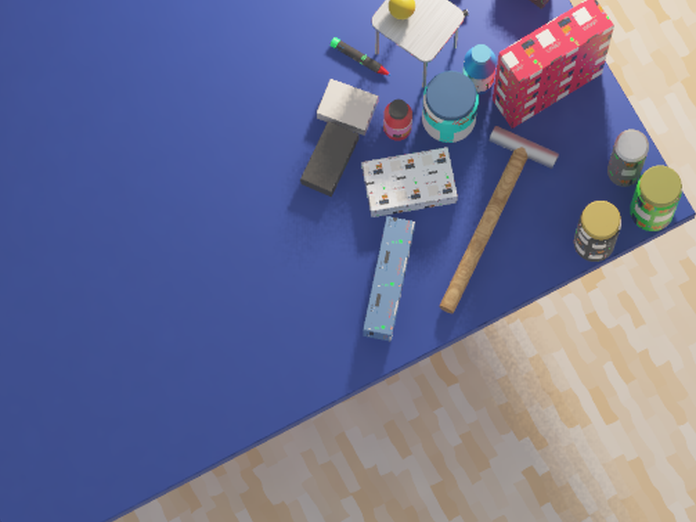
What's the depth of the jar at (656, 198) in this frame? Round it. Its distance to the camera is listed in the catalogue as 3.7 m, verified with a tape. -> 3.7 m.
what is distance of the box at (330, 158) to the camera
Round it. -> Around 3.8 m.
